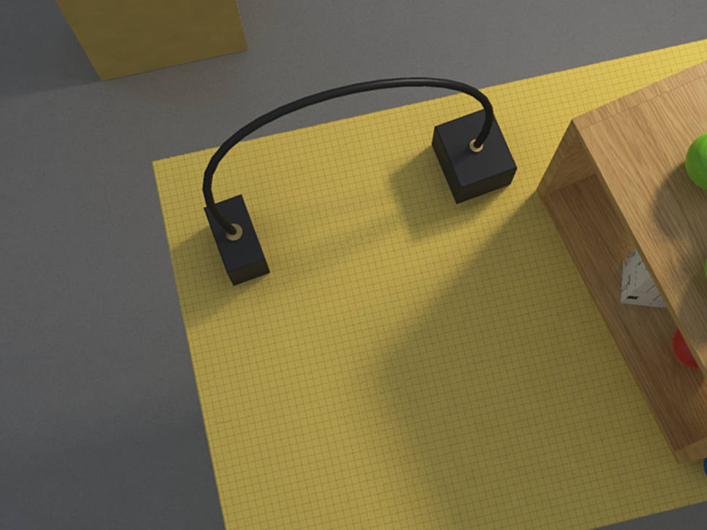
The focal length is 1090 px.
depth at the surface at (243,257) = 1.46 metres
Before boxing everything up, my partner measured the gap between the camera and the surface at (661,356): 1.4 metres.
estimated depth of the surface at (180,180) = 1.48 metres
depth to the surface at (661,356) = 1.4 metres
